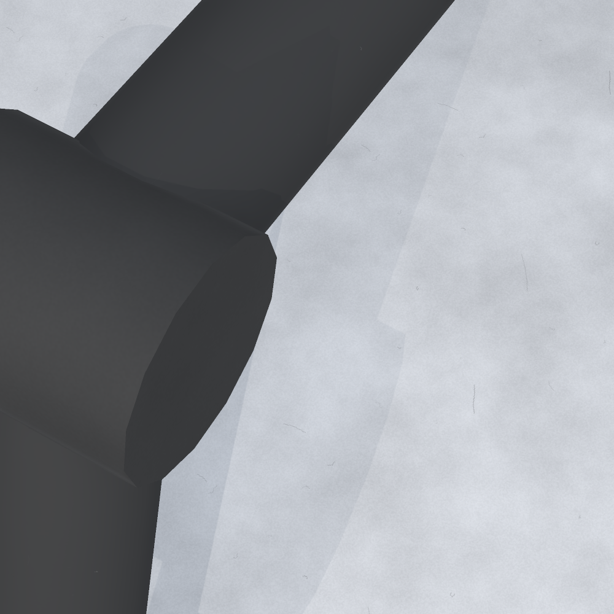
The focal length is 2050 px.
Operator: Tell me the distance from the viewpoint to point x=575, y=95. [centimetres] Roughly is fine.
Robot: 99 cm.
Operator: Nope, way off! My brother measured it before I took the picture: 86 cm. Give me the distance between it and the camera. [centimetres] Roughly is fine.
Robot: 86 cm.
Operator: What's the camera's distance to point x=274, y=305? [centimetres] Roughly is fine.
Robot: 81 cm.
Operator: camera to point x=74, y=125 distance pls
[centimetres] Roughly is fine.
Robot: 85 cm.
